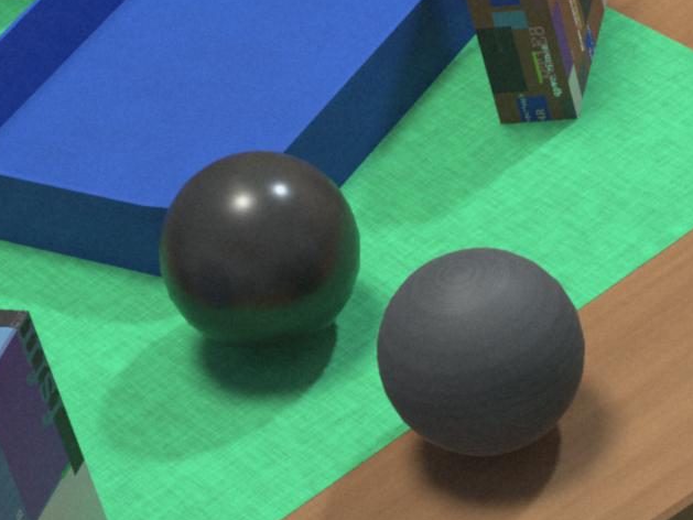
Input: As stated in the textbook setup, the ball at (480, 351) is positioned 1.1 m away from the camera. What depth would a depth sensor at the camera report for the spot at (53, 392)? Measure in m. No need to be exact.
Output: 1.1 m
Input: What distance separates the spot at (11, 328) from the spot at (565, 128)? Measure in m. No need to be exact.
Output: 0.2 m
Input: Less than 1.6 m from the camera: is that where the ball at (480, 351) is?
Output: yes
